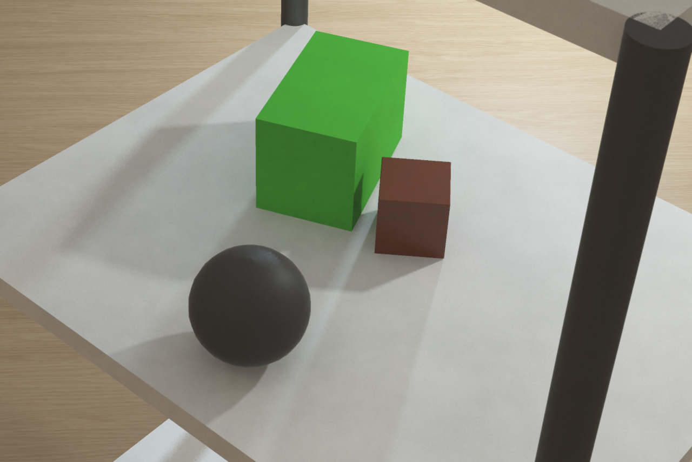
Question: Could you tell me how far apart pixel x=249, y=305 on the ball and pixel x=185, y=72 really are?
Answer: about 77.9 centimeters

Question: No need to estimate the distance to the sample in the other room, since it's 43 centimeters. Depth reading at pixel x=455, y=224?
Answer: about 70 centimeters

